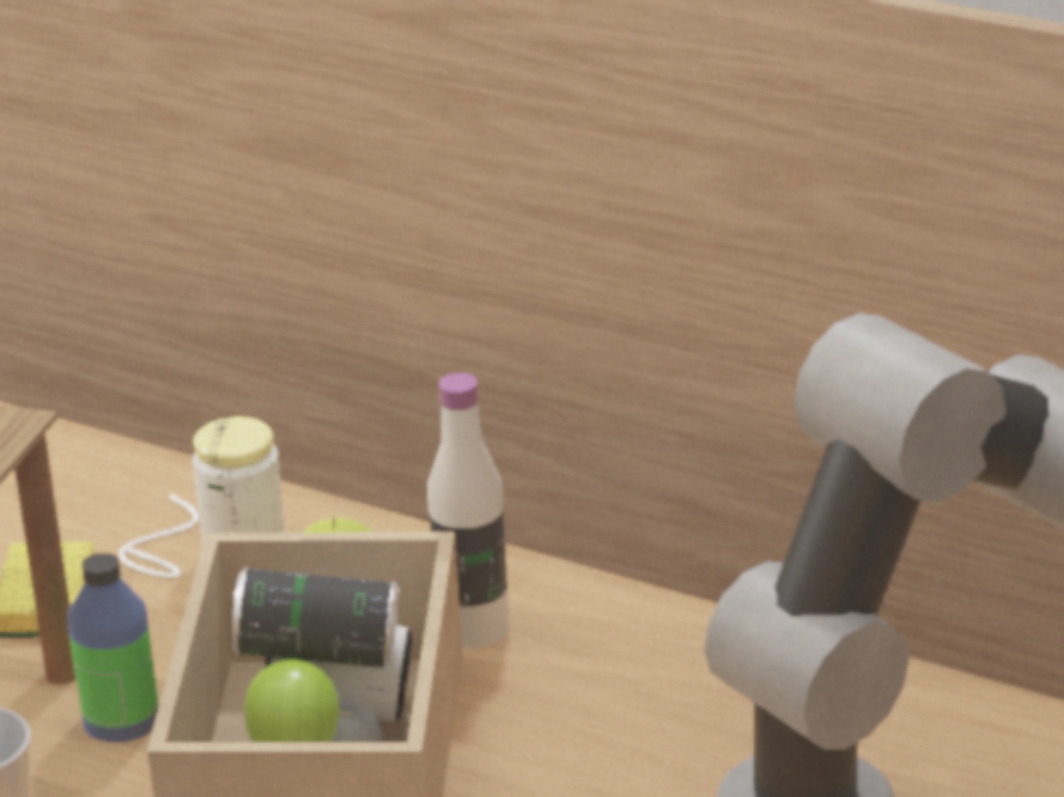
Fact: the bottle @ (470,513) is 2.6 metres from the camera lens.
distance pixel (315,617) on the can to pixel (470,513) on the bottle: 0.2 metres
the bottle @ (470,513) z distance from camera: 2.6 metres
